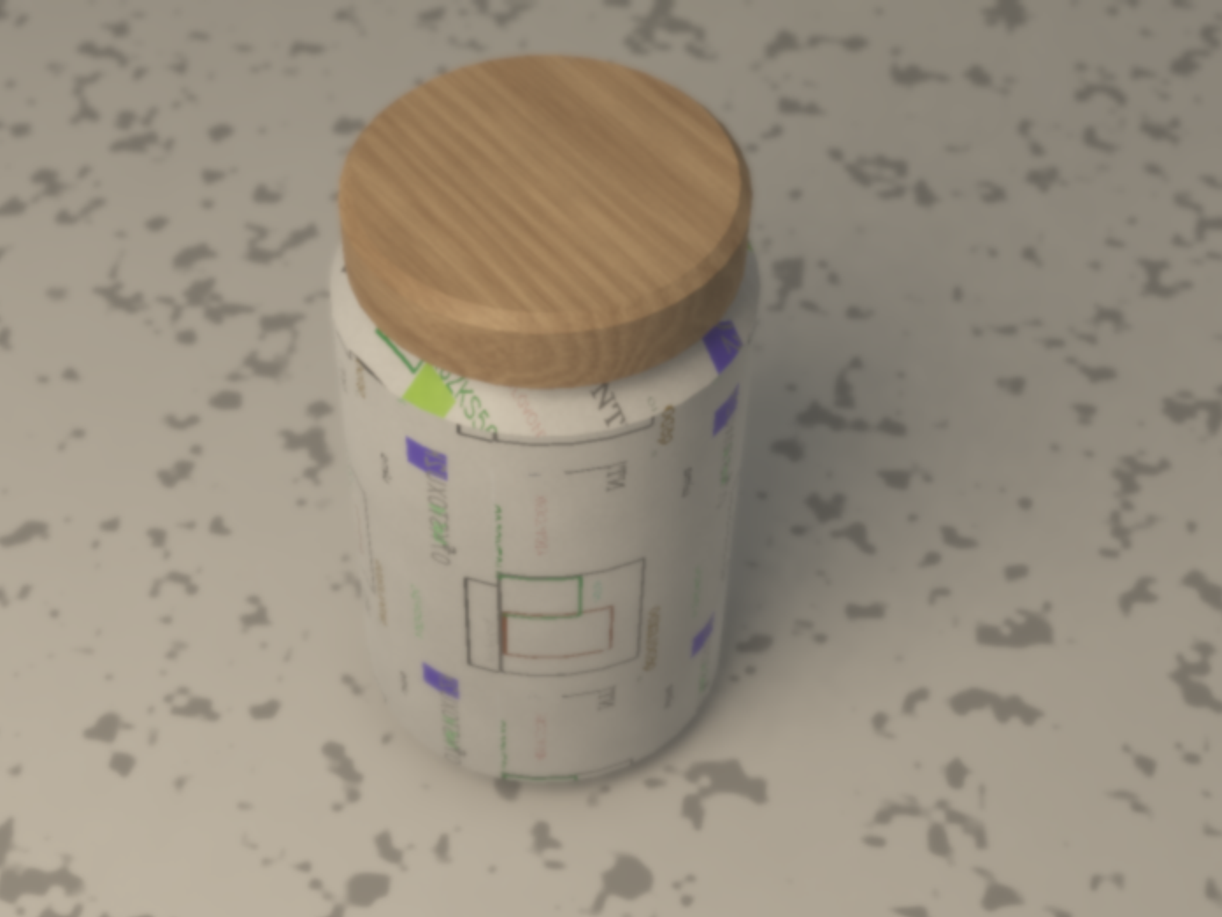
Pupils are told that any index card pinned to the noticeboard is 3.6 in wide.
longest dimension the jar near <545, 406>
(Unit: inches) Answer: It measures roughly 4.9 in.
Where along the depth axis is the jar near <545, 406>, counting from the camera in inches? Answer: About 11.9 in from the camera.
